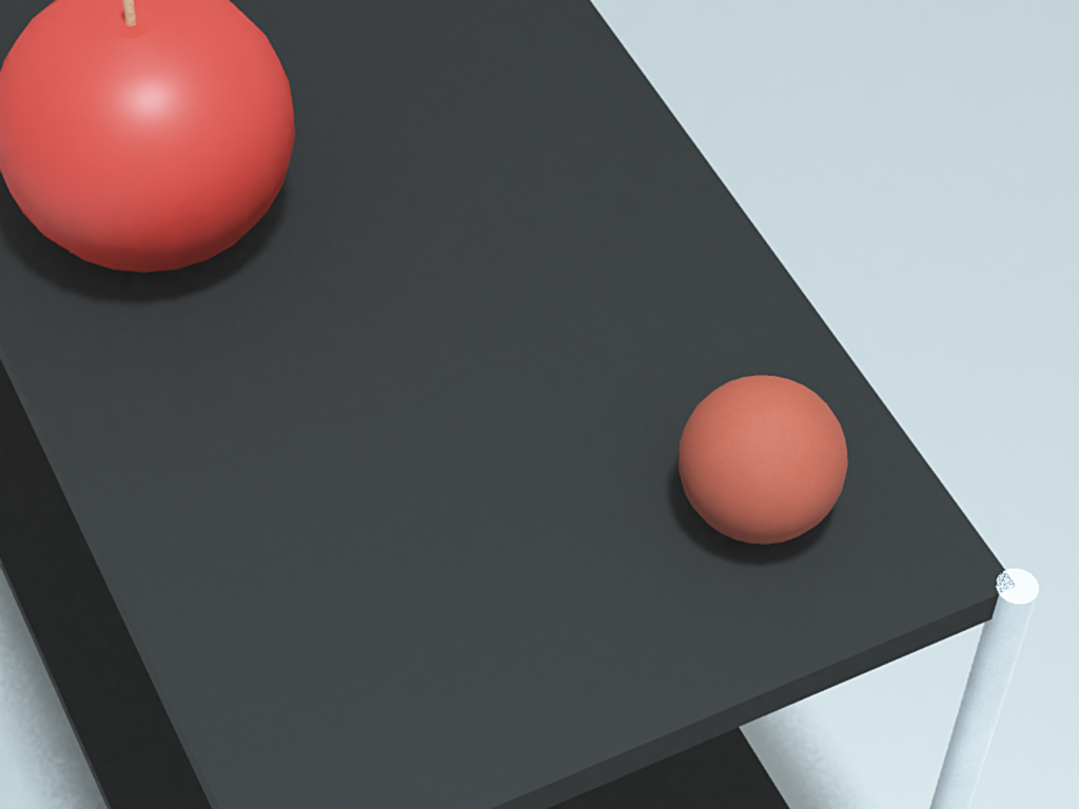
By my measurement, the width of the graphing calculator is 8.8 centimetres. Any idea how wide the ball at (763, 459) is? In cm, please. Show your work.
Distance from the camera ≈ 59.6 cm
Opposite edges: (679, 459), (846, 459)
Span in the image = 846 - 679 = 167 px
Focal length ≈ 2560 px
True span = distance from the camera * span in the image / focal length = 59.6 * 167 / 2560 = 3.9 cm
